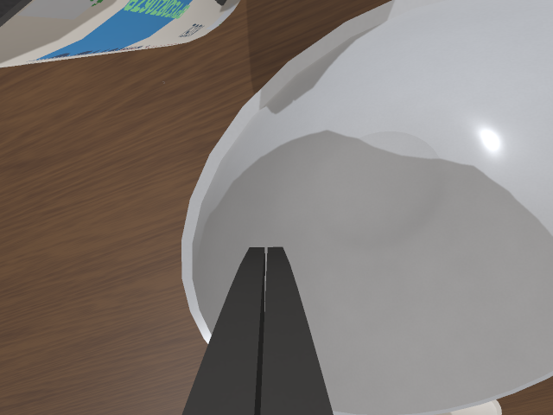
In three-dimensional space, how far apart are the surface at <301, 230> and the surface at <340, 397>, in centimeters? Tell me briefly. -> roughly 7 centimetres
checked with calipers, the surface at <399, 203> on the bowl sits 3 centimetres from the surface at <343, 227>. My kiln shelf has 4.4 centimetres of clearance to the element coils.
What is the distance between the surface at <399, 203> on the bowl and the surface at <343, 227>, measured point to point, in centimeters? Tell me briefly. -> Using the given value, 3 centimetres.
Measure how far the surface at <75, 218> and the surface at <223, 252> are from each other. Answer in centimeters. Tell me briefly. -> It comes to 9 centimetres.
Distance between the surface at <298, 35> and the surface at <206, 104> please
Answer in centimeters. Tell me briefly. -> Straight line: 5 centimetres.
